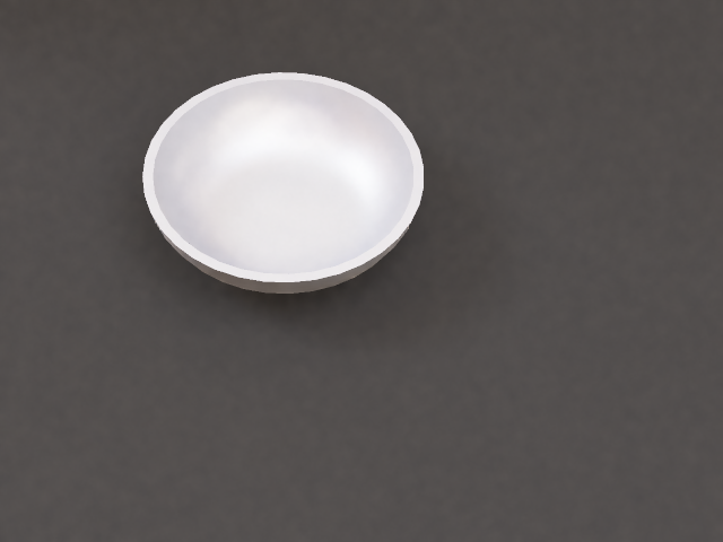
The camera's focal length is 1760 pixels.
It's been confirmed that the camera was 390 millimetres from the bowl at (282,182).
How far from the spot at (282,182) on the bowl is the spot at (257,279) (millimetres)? 42 millimetres.
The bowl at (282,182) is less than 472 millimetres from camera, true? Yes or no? Yes.
